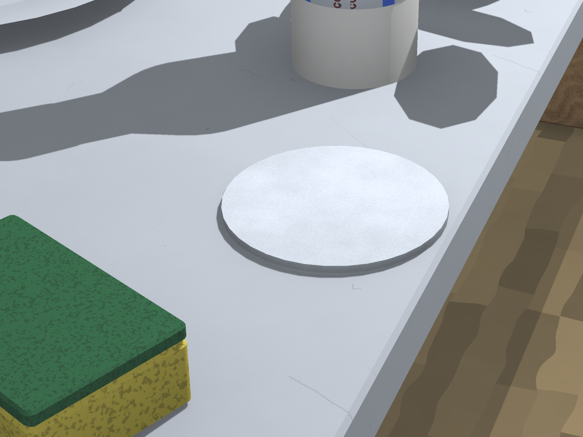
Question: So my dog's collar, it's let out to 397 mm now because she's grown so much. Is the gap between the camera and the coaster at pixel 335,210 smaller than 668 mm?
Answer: Yes.

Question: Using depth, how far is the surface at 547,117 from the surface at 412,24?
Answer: They're about 1452 mm apart.

